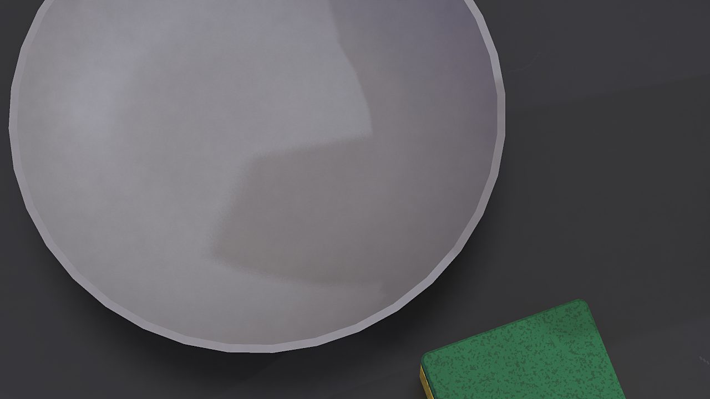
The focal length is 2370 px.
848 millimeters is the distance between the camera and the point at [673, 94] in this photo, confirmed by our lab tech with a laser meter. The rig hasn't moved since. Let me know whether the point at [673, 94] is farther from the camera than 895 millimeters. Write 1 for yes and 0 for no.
0
